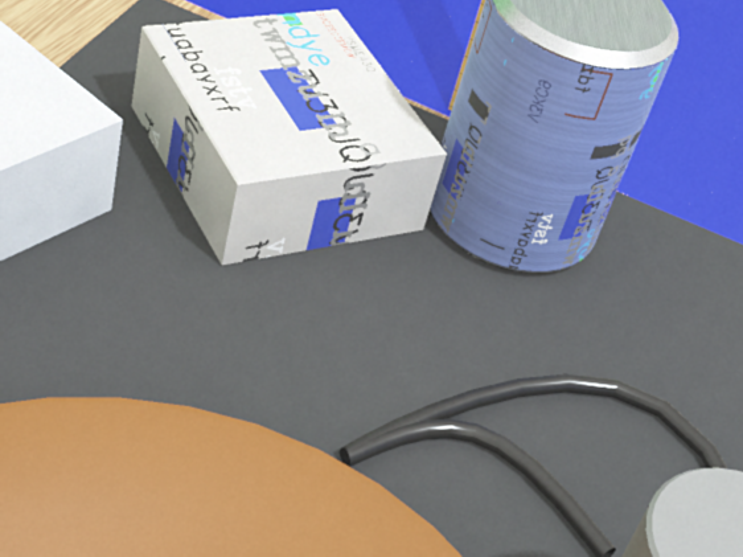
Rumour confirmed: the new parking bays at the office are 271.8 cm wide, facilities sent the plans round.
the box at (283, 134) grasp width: 10.5 cm
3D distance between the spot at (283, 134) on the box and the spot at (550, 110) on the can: 10.2 cm
